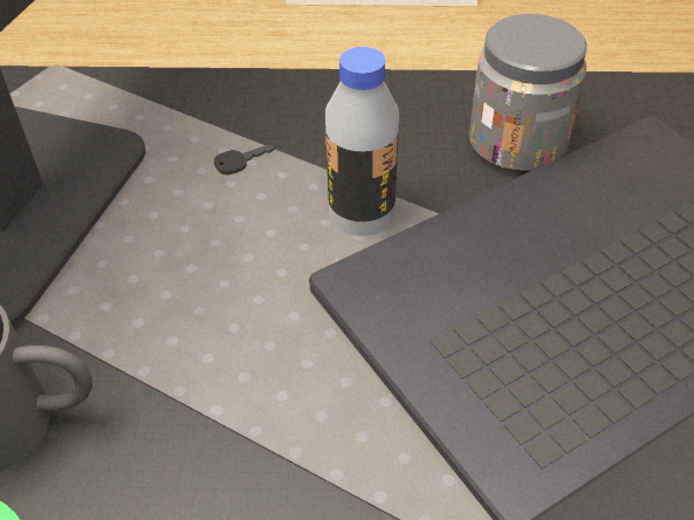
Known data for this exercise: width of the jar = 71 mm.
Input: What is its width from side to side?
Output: 71 mm
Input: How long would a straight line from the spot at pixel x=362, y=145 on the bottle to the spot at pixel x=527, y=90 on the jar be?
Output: It comes to 129 mm.
